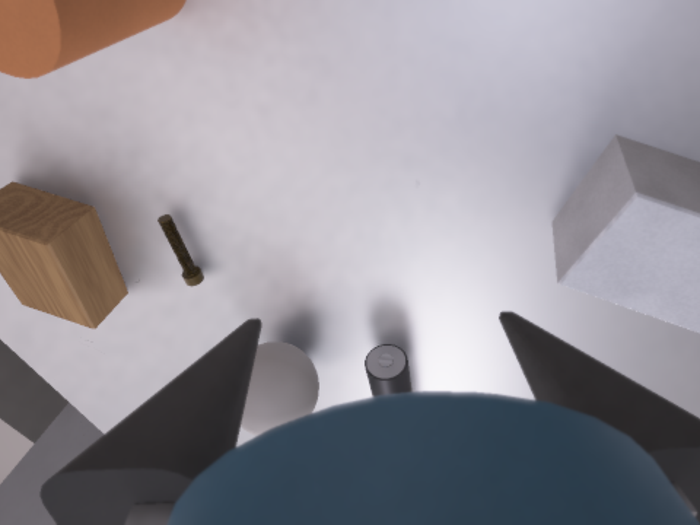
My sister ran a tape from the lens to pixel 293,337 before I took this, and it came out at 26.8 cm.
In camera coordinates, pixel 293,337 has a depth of 26.8 cm.
